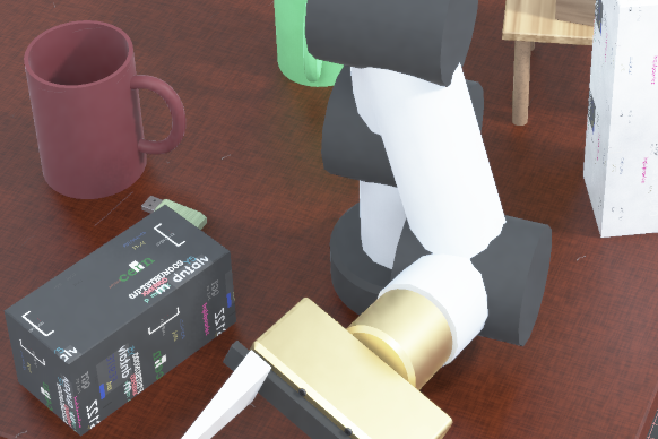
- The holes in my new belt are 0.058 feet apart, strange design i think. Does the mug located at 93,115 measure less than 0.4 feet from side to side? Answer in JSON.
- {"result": true}
